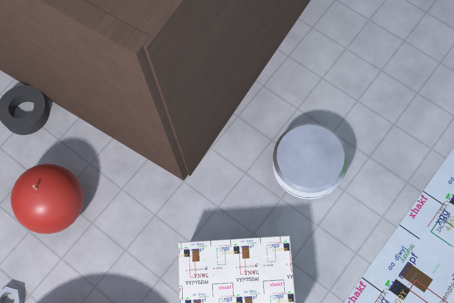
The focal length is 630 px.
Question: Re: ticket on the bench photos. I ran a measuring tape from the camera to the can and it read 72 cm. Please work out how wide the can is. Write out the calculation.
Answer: Depth = 72.0 cm, as given
Endpoints: (273, 161), (347, 161)
Size in the image = 347 − 273 = 74 px
True size = depth × size in the image / focal length = 72.0 × 74 / 630 = 8.5 cm
